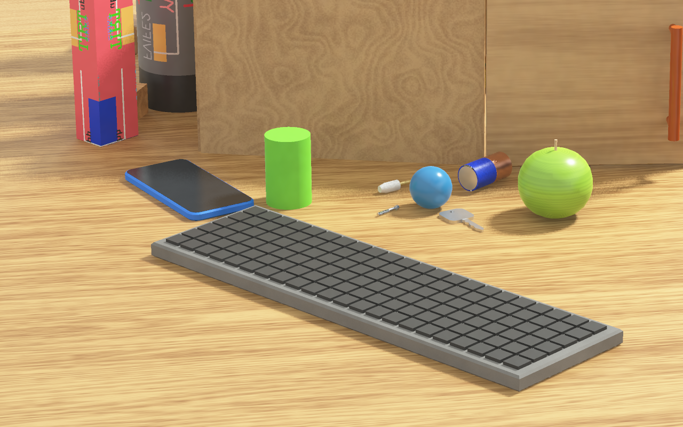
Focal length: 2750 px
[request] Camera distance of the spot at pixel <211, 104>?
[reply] 2.69 meters.
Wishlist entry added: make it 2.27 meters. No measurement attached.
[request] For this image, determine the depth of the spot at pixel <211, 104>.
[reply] 2.69 meters.
